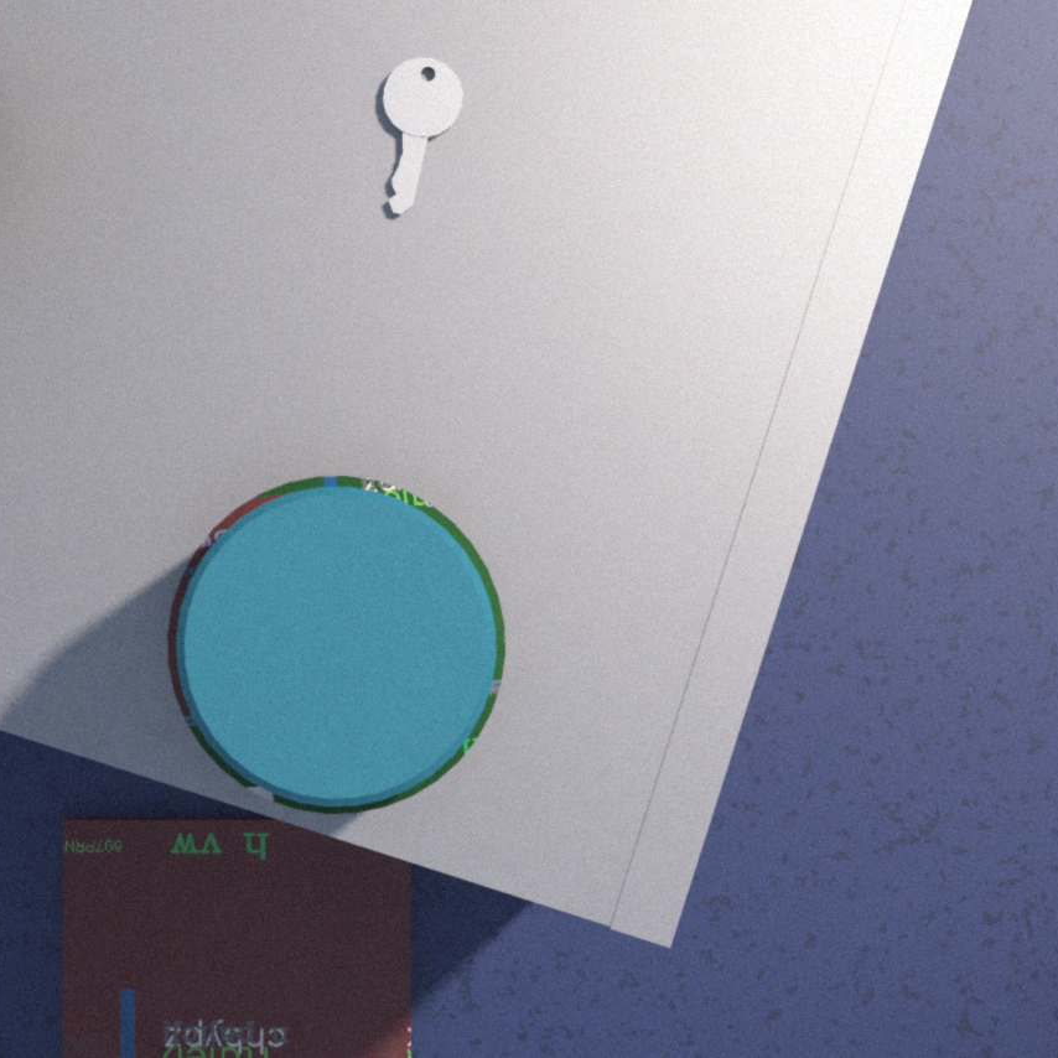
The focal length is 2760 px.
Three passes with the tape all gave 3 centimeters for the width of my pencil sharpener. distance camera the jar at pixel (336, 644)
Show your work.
Real size ≈ 7.8 cm
Edges: (176, 591), (496, 698)
Apparent size = √((496 − 176)² + (698 − 591)²) = 337 px
Depth = focal length × real size ÷ apparent size = 2760 × 7.8 ÷ 337 = 63.9 cm
